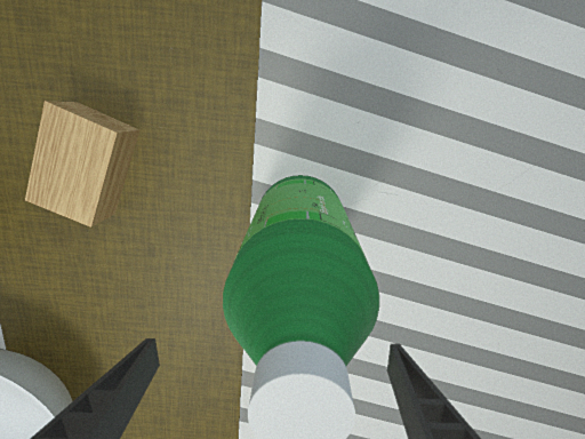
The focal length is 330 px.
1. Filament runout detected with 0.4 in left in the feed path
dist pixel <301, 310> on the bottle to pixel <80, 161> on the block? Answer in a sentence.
The distance from pixel <301, 310> on the bottle to pixel <80, 161> on the block is 7.6 in.
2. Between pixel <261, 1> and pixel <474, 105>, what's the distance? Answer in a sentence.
Going straight from pixel <261, 1> to pixel <474, 105> covers 6.5 in.
